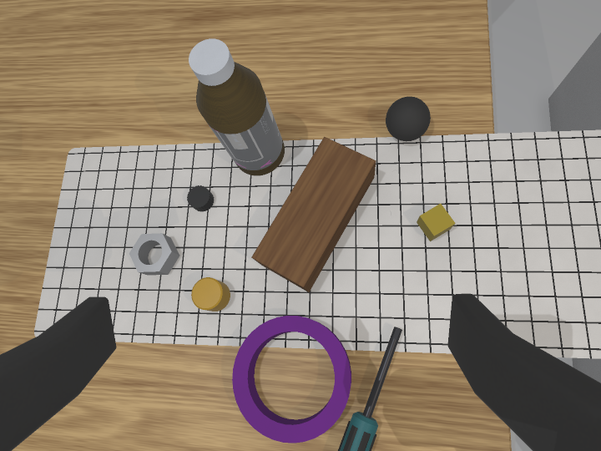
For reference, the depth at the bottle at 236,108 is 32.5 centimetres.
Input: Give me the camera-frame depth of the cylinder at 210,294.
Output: around 38.4 centimetres
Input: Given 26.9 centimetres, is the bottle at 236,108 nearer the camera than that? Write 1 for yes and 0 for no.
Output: 0
